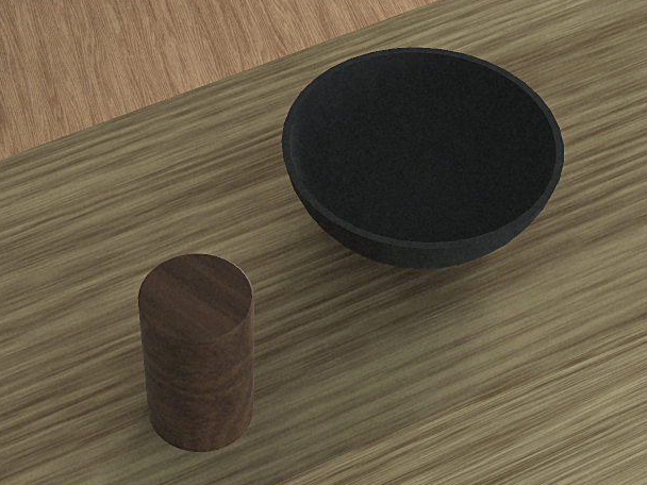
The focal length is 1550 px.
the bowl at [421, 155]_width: 10.5 cm.
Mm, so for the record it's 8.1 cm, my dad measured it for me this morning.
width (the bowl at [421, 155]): 8.1 cm.
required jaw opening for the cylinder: 2.9 cm.
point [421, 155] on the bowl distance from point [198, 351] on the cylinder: 13.6 cm.
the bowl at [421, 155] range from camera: 48.7 cm.
